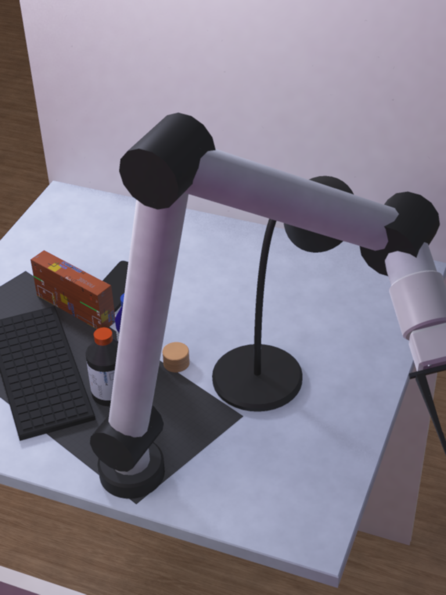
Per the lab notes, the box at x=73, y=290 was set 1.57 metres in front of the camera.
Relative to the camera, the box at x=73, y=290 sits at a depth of 1.57 metres.
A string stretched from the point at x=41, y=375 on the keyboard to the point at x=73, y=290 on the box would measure 0.15 metres.
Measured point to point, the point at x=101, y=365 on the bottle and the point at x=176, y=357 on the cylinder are 0.13 metres apart.
